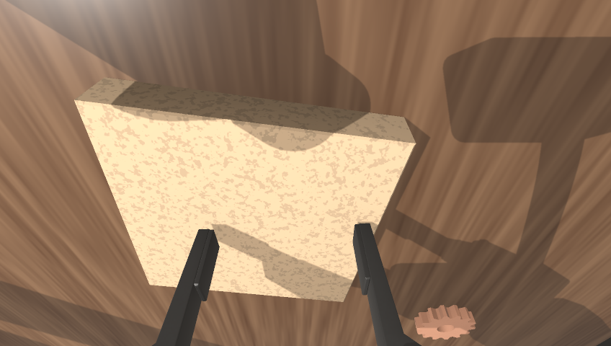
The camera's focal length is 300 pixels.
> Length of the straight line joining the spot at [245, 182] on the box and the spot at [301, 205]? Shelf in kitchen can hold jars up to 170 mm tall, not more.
27 mm
